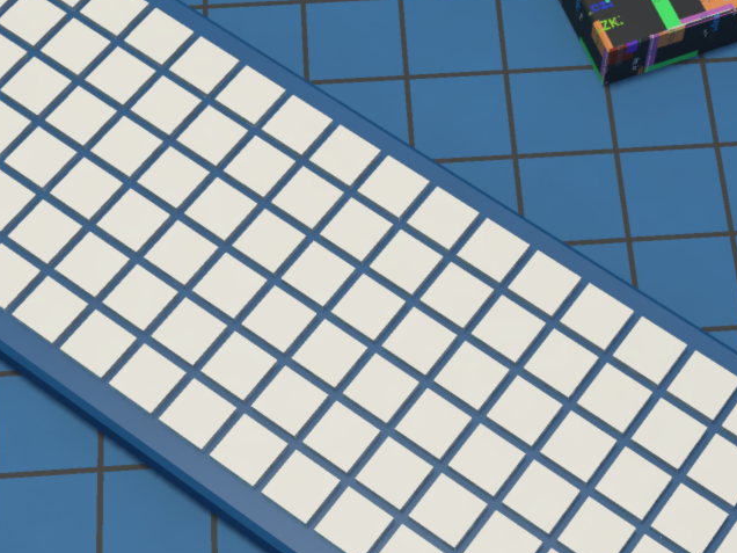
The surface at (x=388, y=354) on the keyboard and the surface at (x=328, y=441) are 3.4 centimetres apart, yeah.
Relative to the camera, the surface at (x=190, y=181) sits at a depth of 58.1 centimetres.
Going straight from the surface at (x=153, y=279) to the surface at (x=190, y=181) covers 3.6 centimetres.
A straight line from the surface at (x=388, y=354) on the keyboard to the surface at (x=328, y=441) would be 3.4 centimetres long.
